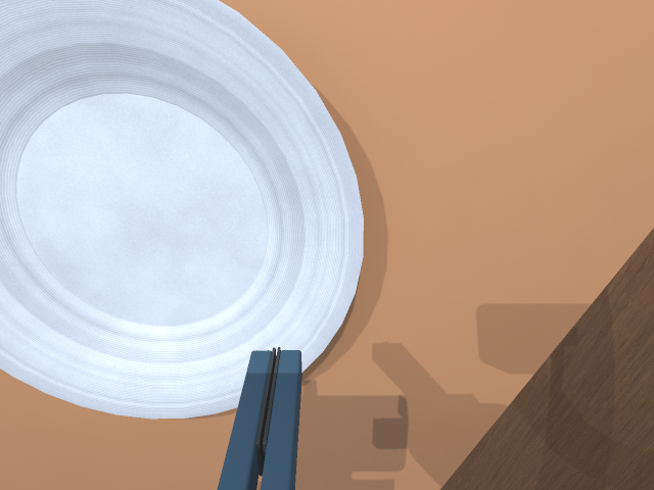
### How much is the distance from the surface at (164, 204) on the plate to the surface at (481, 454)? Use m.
1.292

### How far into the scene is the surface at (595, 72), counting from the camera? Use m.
0.155

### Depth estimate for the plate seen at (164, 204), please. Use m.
0.174

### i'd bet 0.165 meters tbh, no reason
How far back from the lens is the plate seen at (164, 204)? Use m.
0.174

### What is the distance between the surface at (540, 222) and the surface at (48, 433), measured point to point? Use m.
0.29

